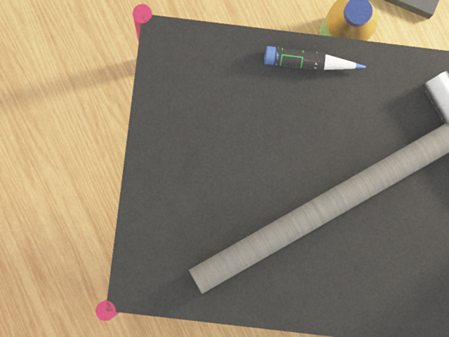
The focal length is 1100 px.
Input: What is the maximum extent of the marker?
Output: around 9.6cm
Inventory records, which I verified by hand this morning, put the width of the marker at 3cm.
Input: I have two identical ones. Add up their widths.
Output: That would be 6cm.
